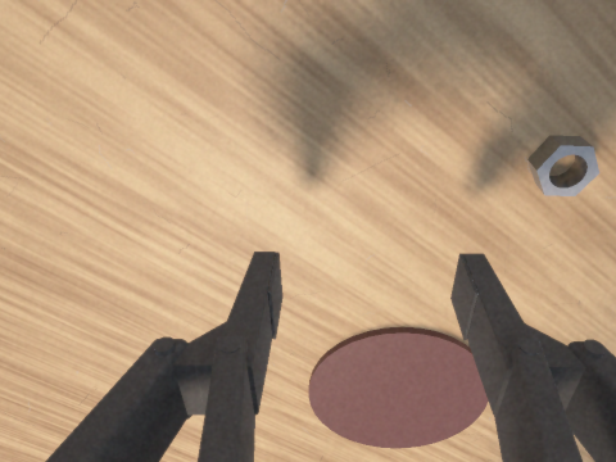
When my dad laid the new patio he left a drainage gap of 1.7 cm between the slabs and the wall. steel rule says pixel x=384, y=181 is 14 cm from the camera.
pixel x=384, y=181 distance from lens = 14 cm
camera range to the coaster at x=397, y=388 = 19.1 cm
